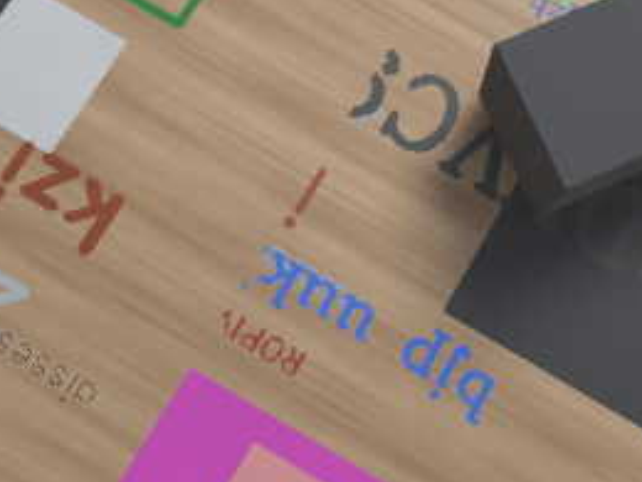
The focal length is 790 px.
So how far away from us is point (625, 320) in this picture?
approximately 17.6 cm
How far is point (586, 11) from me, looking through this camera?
approximately 15.4 cm
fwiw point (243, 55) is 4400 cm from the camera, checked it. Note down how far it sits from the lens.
About 19.4 cm, going by the photo. Is 4400 cm a typo?
